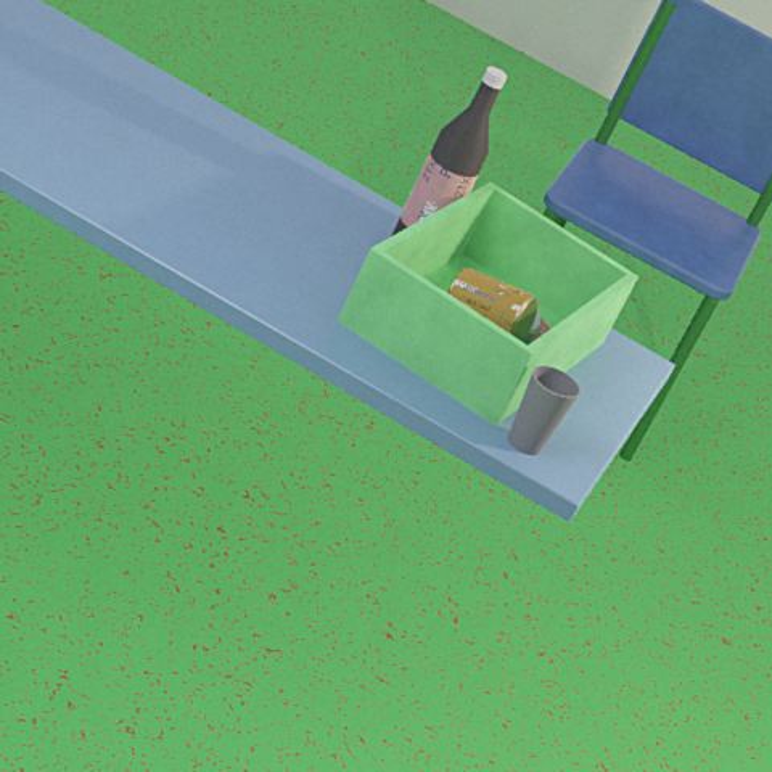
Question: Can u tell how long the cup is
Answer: It's 0.12 m long.

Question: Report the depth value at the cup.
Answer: Approximately 3.09 m.

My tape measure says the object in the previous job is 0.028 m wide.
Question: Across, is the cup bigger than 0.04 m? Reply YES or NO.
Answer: YES

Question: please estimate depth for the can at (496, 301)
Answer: 3.22 m, roughly.

